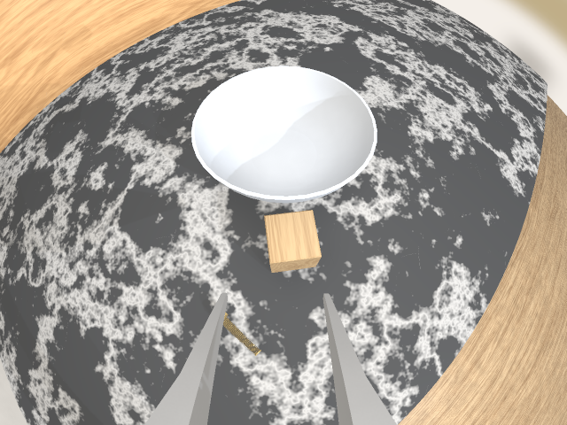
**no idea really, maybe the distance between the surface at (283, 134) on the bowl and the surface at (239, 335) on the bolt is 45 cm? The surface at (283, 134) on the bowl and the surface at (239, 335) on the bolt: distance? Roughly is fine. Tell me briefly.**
Looks like 21 cm.

